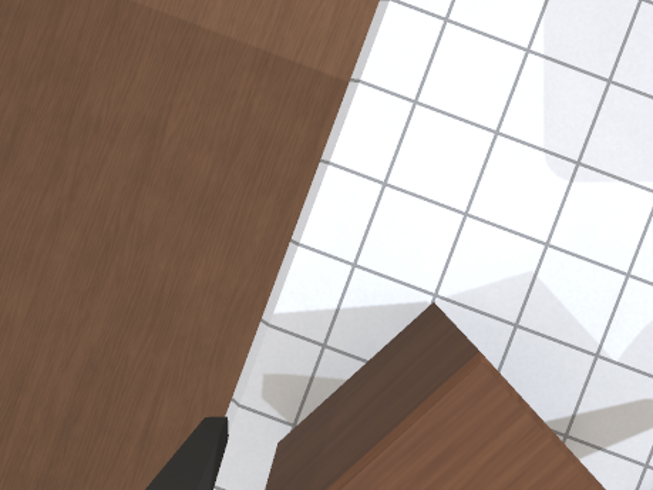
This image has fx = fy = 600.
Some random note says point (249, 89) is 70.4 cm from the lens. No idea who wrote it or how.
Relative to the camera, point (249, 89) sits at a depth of 93.4 cm.
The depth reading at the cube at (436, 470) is 7.9 cm.
